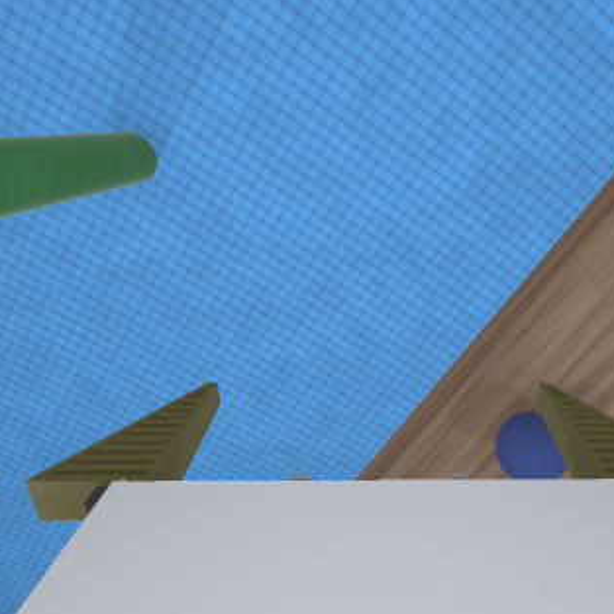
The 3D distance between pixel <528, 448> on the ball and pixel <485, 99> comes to 72.2 cm.
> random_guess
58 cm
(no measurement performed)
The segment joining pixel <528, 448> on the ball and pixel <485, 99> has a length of 72.2 cm.
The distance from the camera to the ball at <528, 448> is 20.9 cm.
